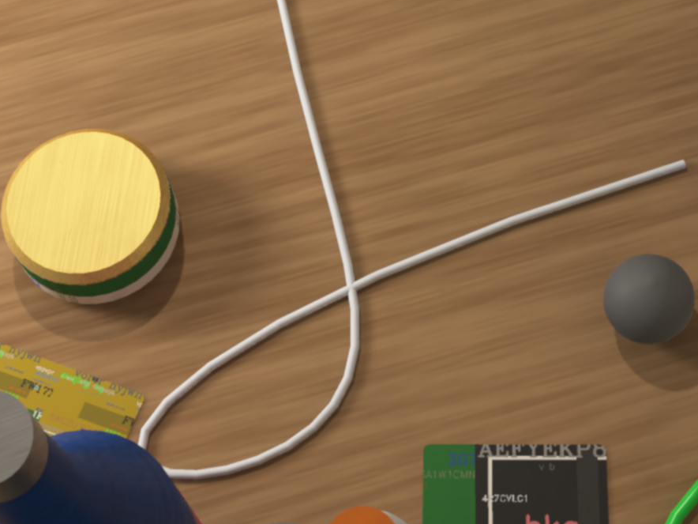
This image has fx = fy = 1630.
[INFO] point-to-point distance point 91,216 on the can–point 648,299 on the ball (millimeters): 272
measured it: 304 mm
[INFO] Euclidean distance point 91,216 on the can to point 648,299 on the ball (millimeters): 304
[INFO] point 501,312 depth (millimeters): 894
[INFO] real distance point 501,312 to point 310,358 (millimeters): 108
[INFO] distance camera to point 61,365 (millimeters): 904
